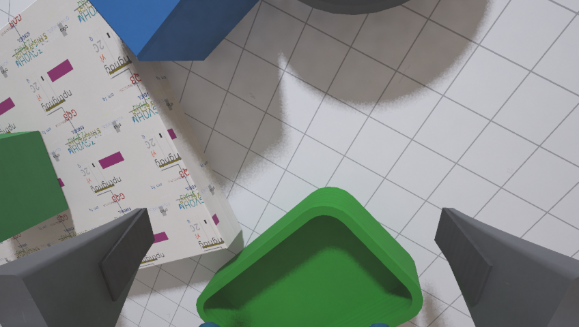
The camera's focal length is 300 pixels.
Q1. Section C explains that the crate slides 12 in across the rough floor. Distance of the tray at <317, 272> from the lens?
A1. 7.2 in.

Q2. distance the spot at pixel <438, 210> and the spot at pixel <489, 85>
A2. 2.5 in.

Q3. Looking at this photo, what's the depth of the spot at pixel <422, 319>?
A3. 7 in.

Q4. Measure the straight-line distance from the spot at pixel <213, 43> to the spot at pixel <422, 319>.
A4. 7.7 in.

